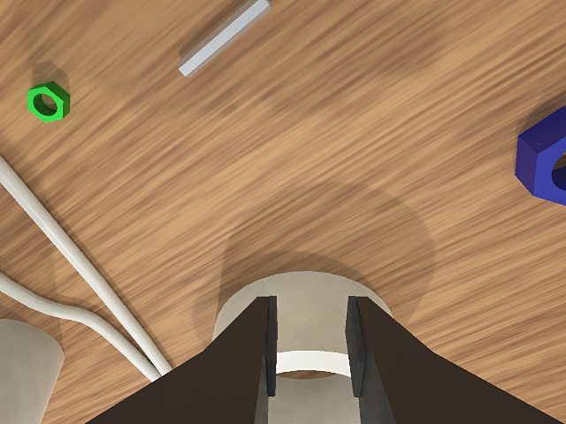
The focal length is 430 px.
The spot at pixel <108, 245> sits 8.2 in from the camera.
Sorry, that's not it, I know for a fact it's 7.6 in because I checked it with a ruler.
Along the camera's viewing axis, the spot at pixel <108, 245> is 7.6 in out.
